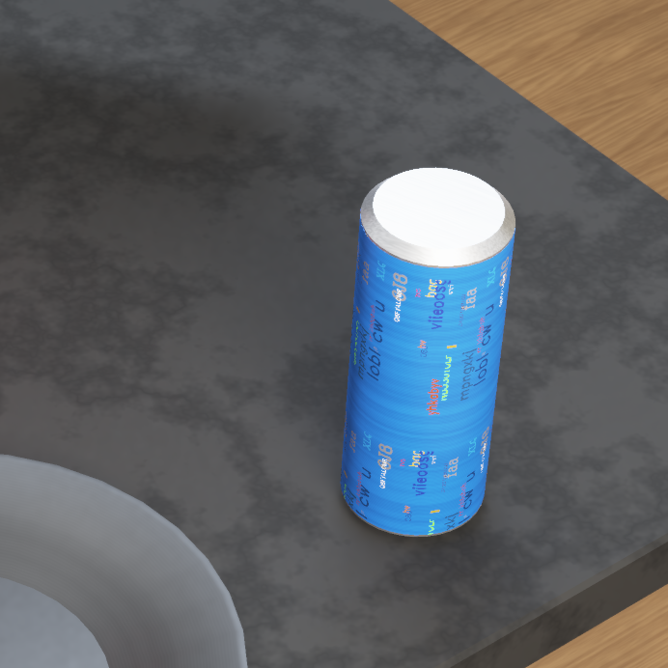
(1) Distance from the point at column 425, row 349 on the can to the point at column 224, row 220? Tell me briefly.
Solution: About 21.9 cm.
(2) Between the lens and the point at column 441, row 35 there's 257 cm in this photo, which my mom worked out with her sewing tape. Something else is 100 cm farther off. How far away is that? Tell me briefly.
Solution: It works out to 357 cm.
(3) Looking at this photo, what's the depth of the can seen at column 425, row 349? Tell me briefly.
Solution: Depth: 102.3 cm.
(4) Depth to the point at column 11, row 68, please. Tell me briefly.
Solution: 129.6 cm from the camera.
